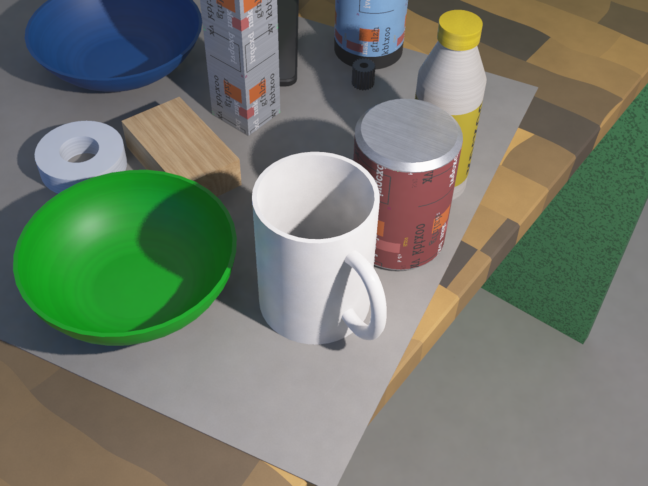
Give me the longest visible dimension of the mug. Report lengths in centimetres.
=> Around 13 centimeters.
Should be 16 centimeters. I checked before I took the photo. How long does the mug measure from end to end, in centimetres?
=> 16 centimeters.
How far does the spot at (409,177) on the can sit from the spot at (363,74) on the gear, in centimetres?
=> Around 28 centimeters.
